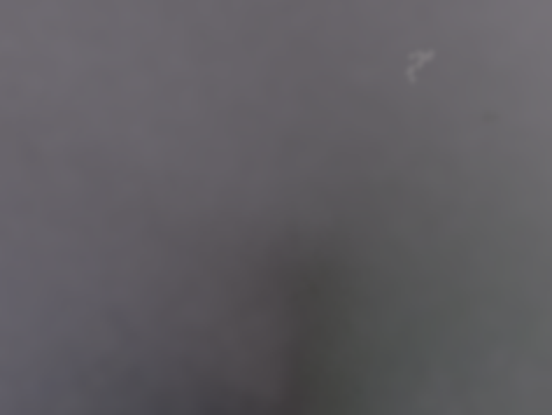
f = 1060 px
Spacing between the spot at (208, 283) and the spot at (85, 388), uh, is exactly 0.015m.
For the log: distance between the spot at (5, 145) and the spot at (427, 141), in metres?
Straight line: 0.032m.

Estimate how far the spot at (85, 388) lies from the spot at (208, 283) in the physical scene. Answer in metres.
That's given as 0.015m.

